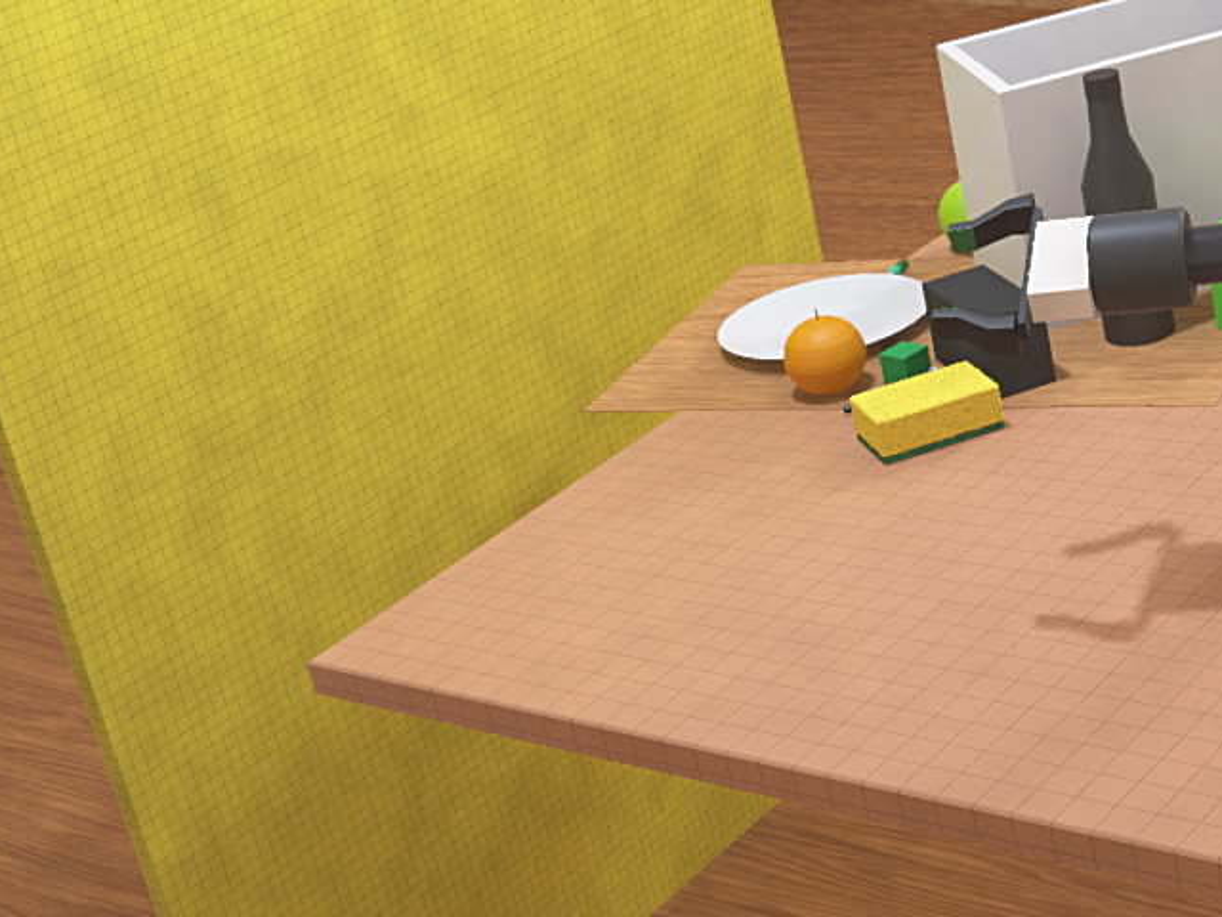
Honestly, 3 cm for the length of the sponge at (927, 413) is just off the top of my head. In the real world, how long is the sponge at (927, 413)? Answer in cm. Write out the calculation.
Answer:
Depth ≈ 204.9 cm
Edges: (858, 433), (997, 390)
Apparent span = sqrt((997 - 858)^2 + (433 - 390)^2) = 145 px
Focal length ≈ 2540 px
Actual span = depth * apparent span / focal length = 204.9 * 145 / 2540 = 11.7 cm
